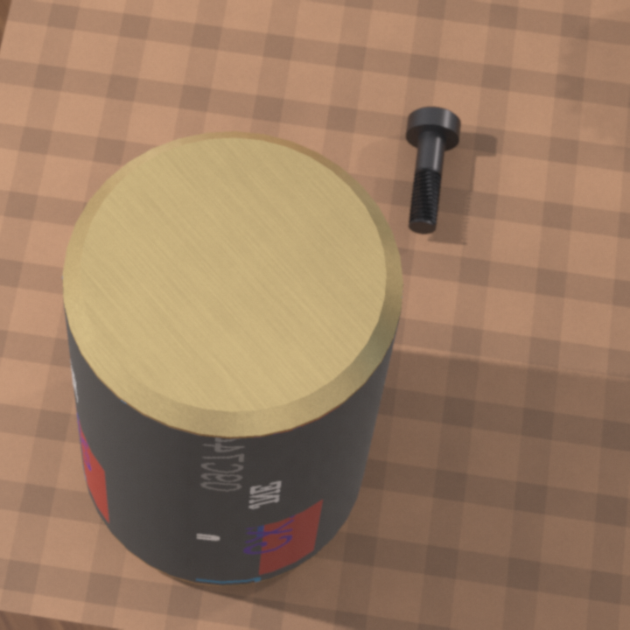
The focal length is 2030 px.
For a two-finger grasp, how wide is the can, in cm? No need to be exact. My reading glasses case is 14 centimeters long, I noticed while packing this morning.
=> 7 centimeters
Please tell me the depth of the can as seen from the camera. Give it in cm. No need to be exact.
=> 43 centimeters
